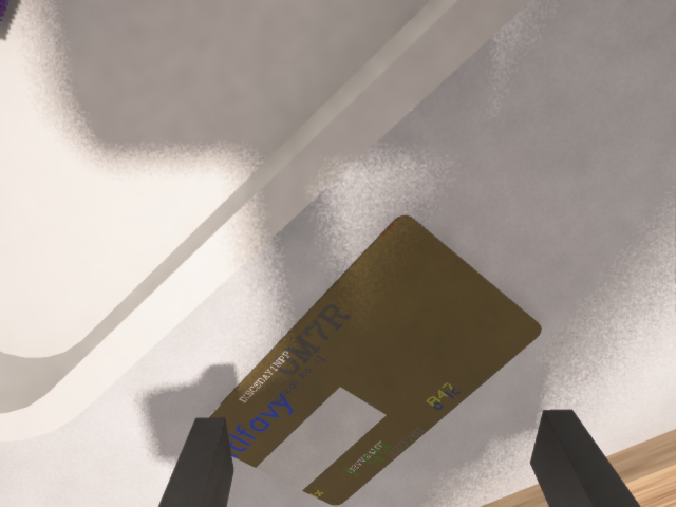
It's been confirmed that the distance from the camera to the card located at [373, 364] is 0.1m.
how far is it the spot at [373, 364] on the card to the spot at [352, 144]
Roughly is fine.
approximately 0.05m
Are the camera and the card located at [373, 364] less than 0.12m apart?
yep
